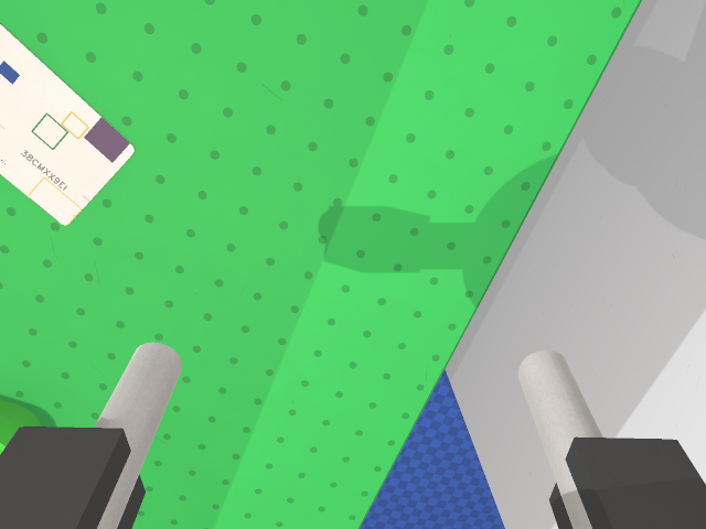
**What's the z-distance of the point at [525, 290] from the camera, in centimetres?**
Depth: 77.9 centimetres.

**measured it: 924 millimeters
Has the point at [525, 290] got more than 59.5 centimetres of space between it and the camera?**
yes

